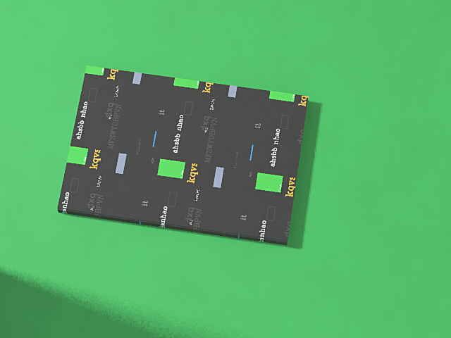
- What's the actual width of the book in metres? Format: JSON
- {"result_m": 0.136}
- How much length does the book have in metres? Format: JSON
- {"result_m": 0.196}
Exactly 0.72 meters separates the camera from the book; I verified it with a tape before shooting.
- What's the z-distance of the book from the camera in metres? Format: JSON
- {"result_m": 0.72}
